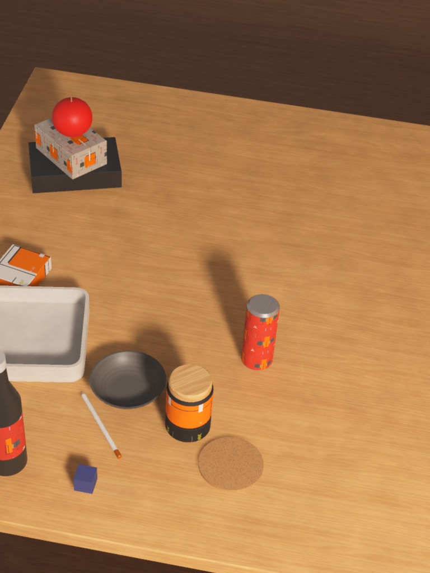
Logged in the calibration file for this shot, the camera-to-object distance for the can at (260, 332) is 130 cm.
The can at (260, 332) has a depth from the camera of 130 cm.
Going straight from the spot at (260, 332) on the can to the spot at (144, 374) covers 15 cm.
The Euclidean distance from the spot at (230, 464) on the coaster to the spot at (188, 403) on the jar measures 9 cm.
